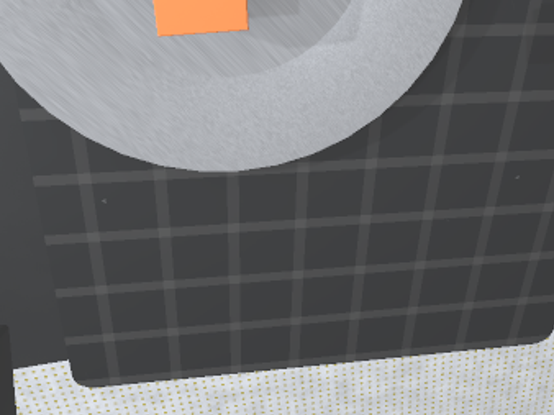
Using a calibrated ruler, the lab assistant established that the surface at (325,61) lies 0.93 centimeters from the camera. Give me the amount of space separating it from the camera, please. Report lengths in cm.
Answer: That 0.93 centimeters doesn't fit this picture. I'd estimate 37.1 centimeters.
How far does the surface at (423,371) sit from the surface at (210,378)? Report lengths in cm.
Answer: 58.9 centimeters
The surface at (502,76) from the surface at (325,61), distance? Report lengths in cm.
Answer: 10.9 centimeters
